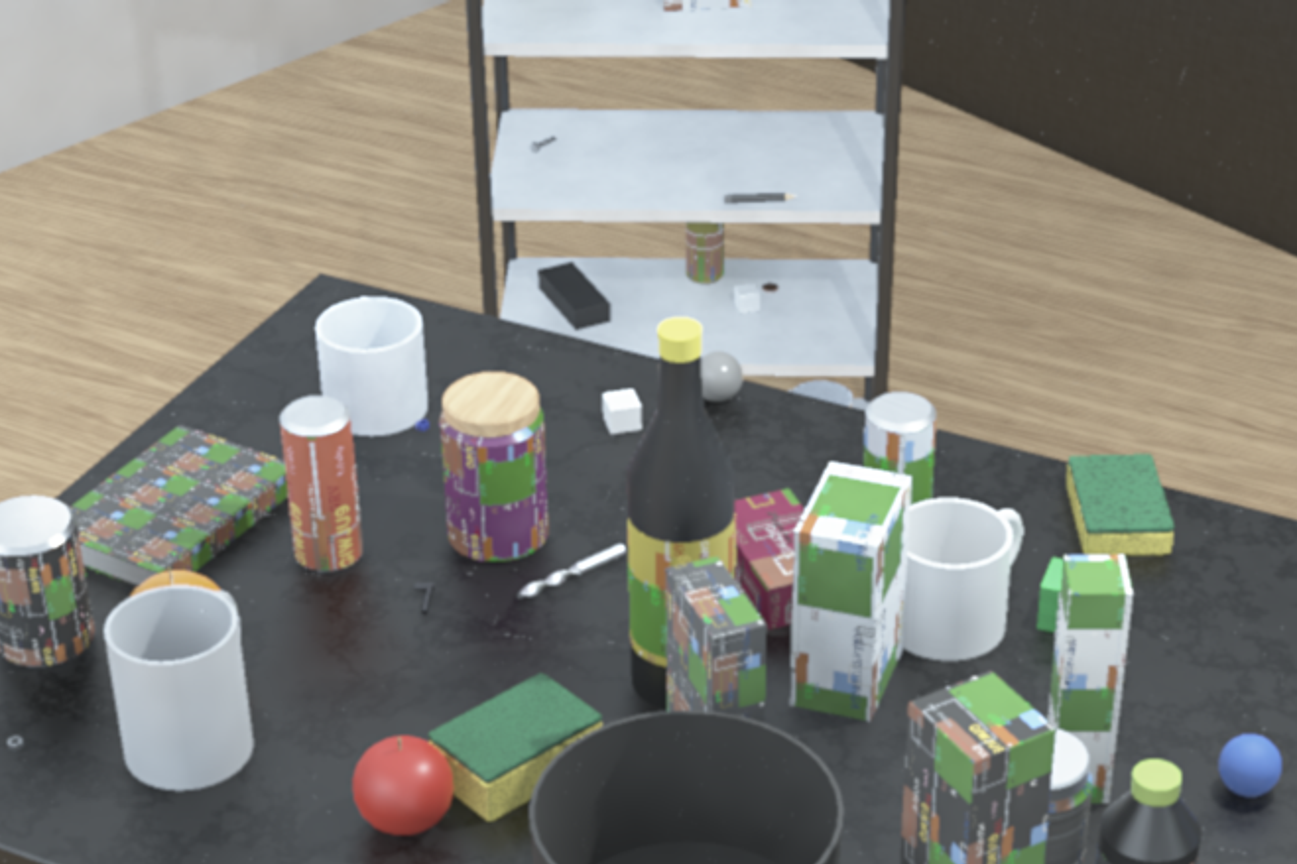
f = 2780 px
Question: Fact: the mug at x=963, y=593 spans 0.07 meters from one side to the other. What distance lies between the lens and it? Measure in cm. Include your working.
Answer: Real span ≈ 7.0 cm (given)
Edges: (906, 576), (1006, 582)
Apparent span = √((1006 − 906)² + (582 − 576)²) = 100 px
Depth = focal length × real span ÷ apparent span = 2780 × 7.0 ÷ 100 = 194.6 cm
